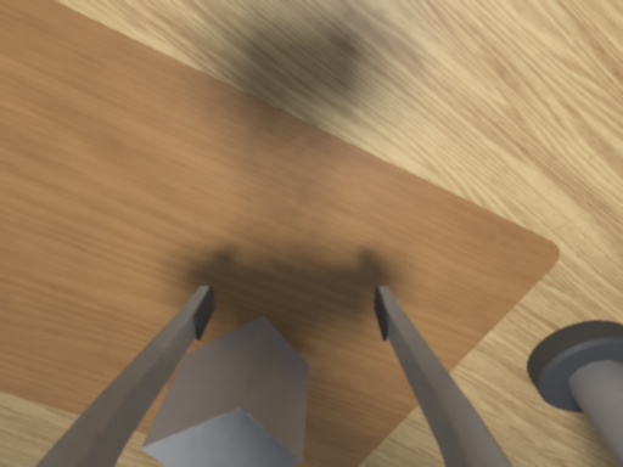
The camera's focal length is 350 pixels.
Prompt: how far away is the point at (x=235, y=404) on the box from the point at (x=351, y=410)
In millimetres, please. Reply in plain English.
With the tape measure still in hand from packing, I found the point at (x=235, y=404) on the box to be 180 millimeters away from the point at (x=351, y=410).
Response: Straight-line distance, the point at (x=235, y=404) on the box to the point at (x=351, y=410): 180 millimeters.

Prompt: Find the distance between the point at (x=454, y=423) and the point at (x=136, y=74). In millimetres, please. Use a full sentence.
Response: Going straight from the point at (x=454, y=423) to the point at (x=136, y=74) covers 254 millimeters.

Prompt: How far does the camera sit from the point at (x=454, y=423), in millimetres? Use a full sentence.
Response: The distance from the camera to the point at (x=454, y=423) is 107 millimeters.

